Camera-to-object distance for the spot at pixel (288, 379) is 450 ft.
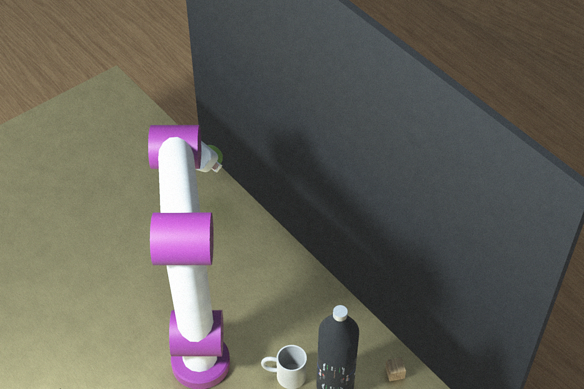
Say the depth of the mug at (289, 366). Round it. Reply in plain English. Roughly 8 ft.
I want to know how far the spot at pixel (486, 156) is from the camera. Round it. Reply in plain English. 7 ft or so.
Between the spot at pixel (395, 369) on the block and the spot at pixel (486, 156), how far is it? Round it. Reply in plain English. Looks like 2 ft.
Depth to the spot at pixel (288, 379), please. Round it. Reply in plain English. That 450 ft doesn't fit this picture. I'd estimate 8 ft.
